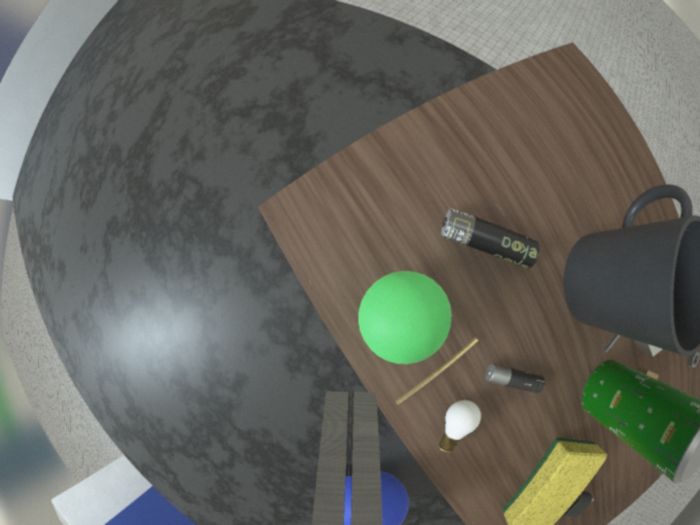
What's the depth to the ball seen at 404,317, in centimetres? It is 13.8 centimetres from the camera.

13.8

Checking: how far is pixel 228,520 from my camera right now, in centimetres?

22.1

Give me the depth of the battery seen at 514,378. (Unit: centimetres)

16.7

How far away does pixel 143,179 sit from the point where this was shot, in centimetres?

23.6

